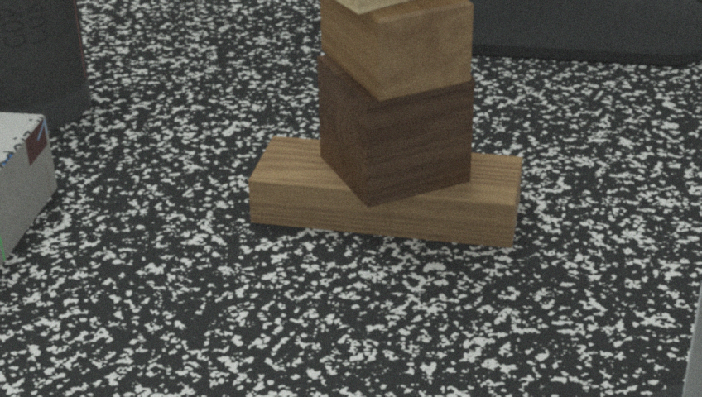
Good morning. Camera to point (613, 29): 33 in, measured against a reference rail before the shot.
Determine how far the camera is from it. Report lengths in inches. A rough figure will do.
33
